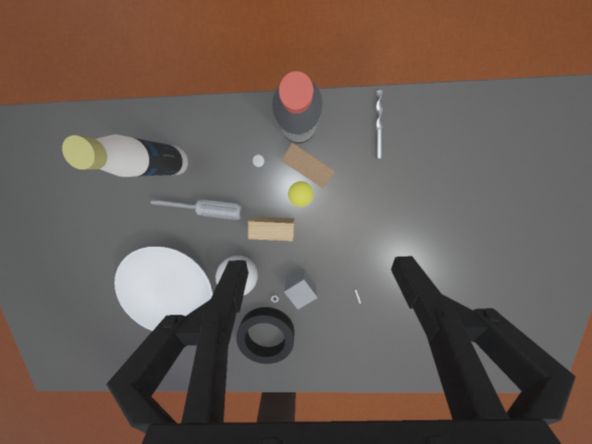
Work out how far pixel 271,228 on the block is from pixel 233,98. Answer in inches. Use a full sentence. Measured in 3D, the distance from pixel 271,228 on the block to pixel 233,98 is 8 inches.
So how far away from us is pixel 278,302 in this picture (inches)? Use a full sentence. Pixel 278,302 has a depth from the camera of 15.4 inches.
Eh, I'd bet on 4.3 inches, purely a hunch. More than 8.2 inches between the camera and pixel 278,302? Yes
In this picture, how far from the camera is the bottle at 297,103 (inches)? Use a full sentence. The bottle at 297,103 is at a depth of 7.3 inches.
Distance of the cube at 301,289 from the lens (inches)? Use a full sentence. The camera sees the cube at 301,289 at a depth of 13.3 inches.
